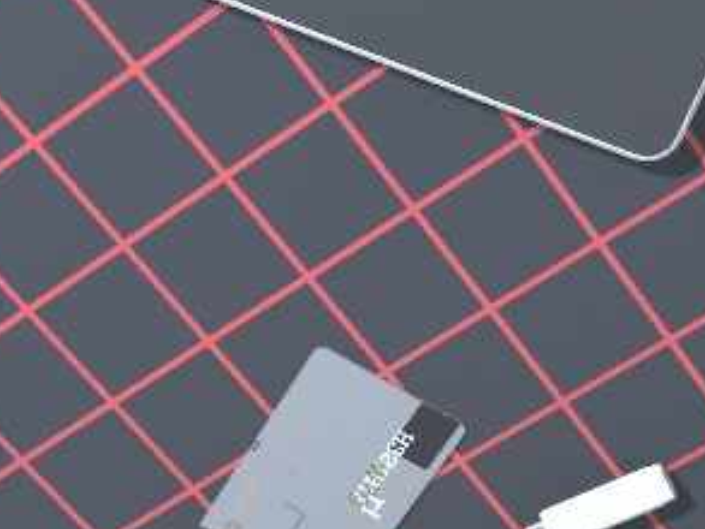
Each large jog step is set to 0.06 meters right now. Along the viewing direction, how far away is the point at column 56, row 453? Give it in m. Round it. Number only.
0.44
